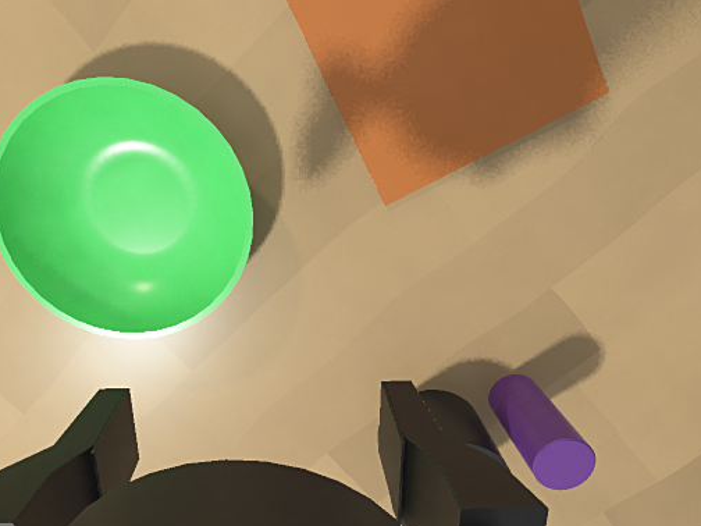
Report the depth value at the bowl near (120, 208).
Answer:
22.9 cm
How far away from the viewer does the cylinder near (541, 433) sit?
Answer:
23.1 cm
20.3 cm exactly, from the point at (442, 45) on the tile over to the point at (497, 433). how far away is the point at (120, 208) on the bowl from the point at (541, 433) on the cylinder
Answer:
21.8 cm
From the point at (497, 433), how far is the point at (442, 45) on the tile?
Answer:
20.3 cm
